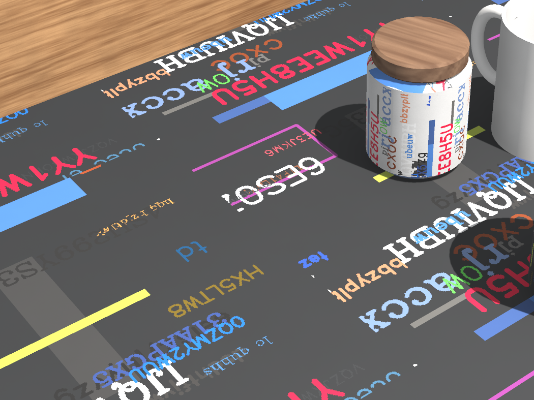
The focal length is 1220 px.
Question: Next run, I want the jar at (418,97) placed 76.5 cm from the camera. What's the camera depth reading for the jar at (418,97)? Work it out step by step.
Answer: Real size ≈ 7.4 cm
Edges: (366, 94), (469, 100)
Apparent size = √((469 - 366)² + (100 - 94)²) = 103 px
Depth = focal length × real size / apparent size = 1220 × 7.4 / 103 = 87.7 cm
